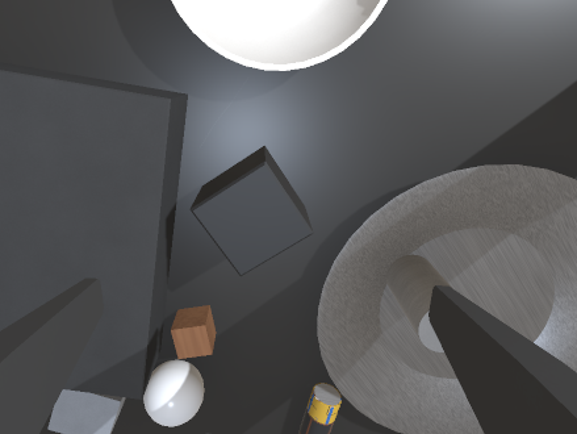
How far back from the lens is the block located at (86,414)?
9.5 in.
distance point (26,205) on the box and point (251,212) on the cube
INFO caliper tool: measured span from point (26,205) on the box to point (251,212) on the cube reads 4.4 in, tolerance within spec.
4.4 in.
